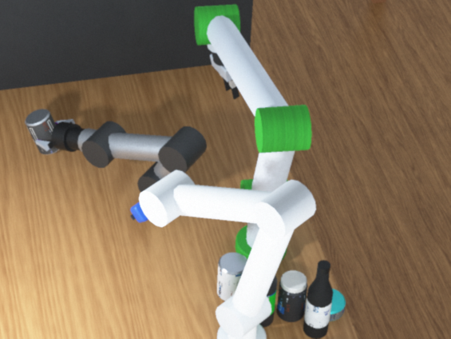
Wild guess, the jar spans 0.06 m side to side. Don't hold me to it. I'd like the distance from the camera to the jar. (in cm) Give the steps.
Physical span ≈ 6.5 cm
Edge pixels: (278, 294), (305, 297)
Span in the image = sqrt((305 - 278)^2 + (297 - 294)^2) = 27 px
Focal length ≈ 1240 px
Depth = focal length * physical span / span in the image = 1240 * 6.5 / 27 = 298.5 cm
